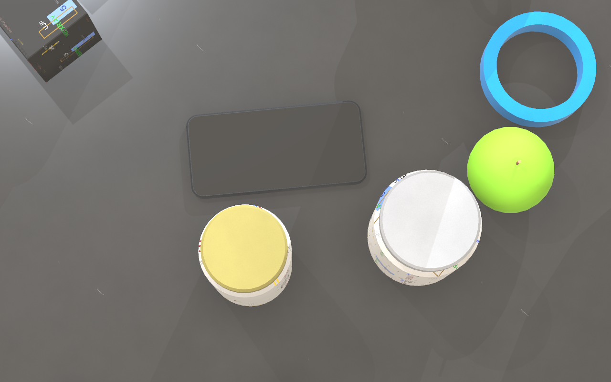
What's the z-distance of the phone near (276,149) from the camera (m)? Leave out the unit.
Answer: 1.148
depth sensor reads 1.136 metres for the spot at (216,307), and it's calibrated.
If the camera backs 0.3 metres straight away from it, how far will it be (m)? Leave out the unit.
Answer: 1.436
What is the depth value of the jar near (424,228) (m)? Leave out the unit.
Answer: 1.024
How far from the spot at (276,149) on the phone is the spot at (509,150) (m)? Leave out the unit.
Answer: 0.204
